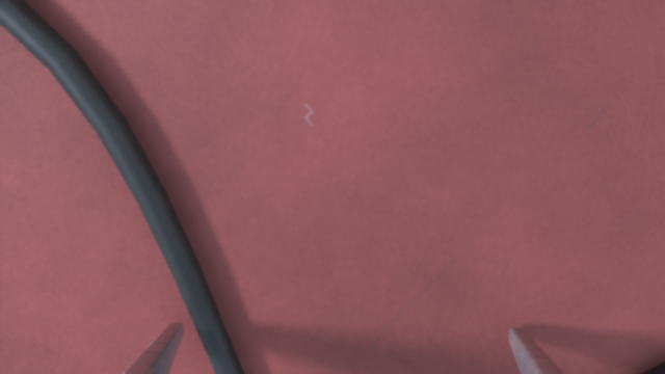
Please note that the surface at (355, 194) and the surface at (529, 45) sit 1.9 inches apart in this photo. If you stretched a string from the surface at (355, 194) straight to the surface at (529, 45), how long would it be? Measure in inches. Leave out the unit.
1.9
